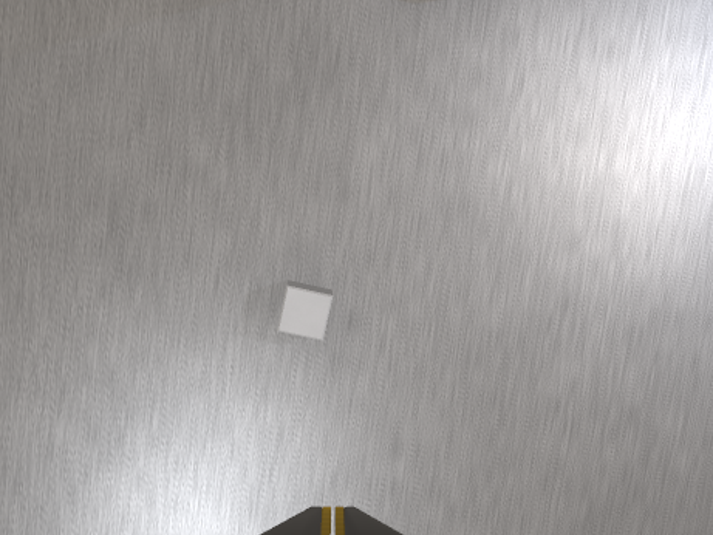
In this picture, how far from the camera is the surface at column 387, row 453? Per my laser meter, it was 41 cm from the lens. 41 cm
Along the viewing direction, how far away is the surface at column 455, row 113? 39.2 cm
